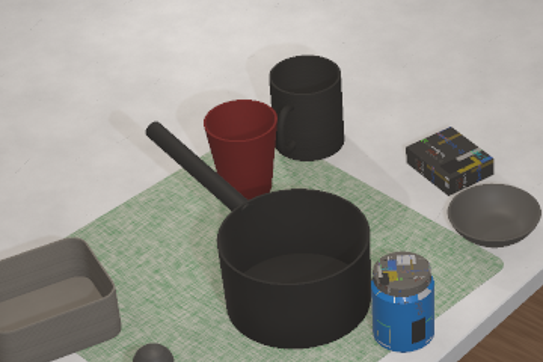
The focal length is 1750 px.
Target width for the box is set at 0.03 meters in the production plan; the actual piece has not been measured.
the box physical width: 0.09 meters
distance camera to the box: 2.15 meters
